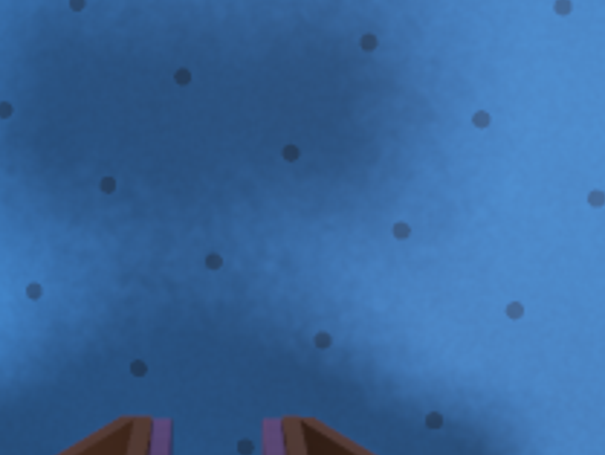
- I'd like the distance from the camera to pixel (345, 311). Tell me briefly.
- Roughly 125 mm from the viewpoint.
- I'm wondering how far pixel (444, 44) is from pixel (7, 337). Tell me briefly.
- approx 62 mm
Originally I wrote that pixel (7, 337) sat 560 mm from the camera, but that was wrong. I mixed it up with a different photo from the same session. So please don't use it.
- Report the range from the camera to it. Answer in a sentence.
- The camera is 127 mm from pixel (7, 337).
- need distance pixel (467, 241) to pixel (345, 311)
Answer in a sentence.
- It's about 16 mm.
